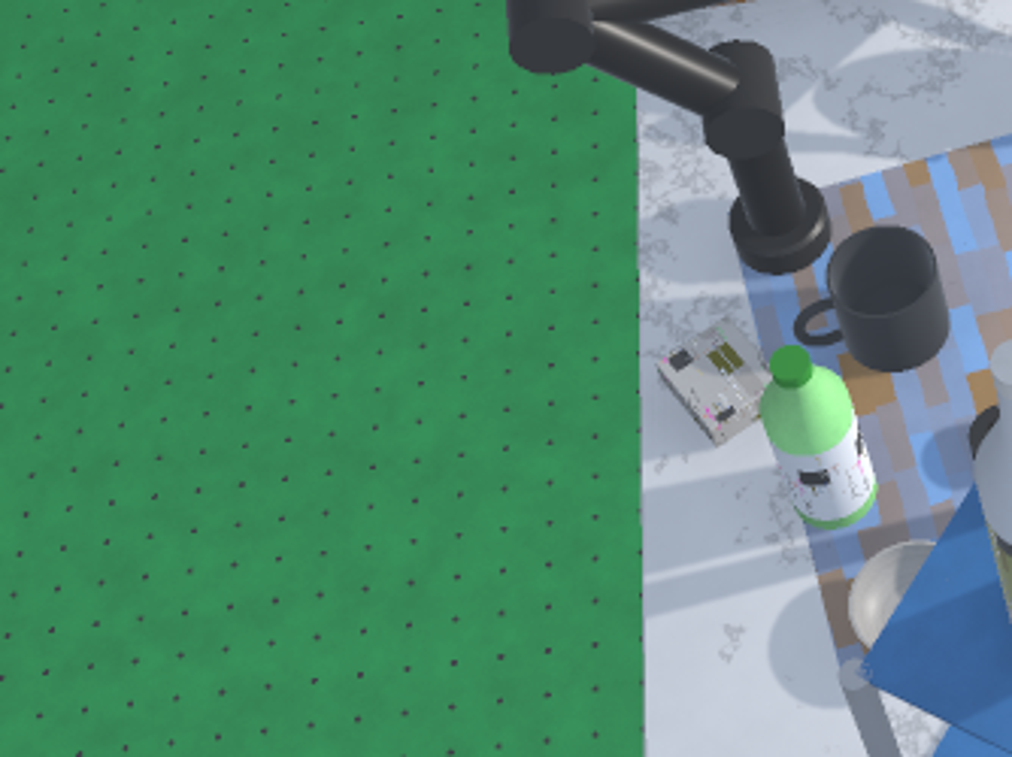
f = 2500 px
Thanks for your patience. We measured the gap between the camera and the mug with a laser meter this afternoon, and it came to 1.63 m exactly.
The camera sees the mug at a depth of 1.63 m.
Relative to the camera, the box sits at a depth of 1.59 m.
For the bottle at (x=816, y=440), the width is 0.05 m.
